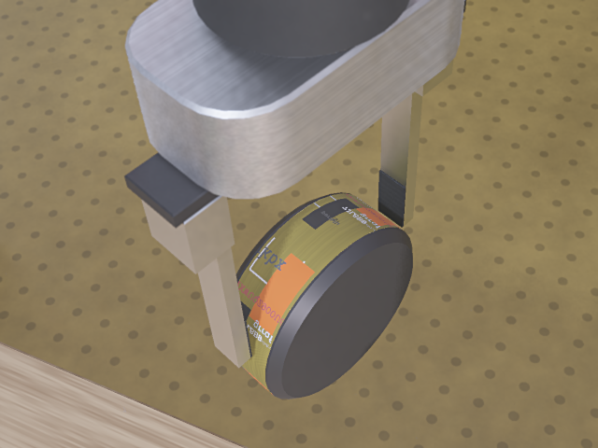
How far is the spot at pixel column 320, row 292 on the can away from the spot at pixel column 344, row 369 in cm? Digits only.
7

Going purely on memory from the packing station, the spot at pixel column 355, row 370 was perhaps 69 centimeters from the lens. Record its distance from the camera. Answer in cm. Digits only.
138

